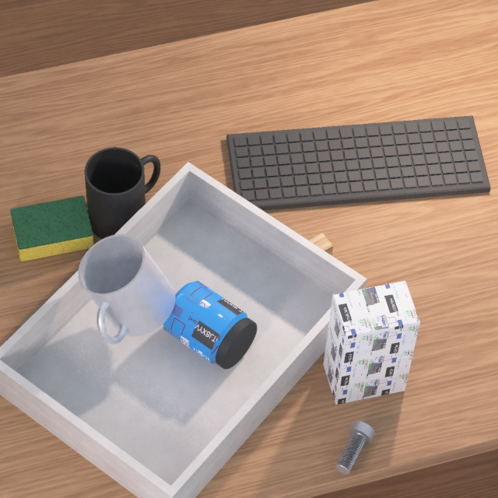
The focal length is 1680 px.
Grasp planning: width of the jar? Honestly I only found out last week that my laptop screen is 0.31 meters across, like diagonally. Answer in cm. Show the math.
Depth ≈ 215.6 cm
Edge pixels: (192, 349), (226, 300)
Size in the image = sqrt((226 - 192)^2 + (349 - 300)^2) = 60 px
Real size = depth * size in the image / focal length = 215.6 * 60 / 1680 = 7.7 cm
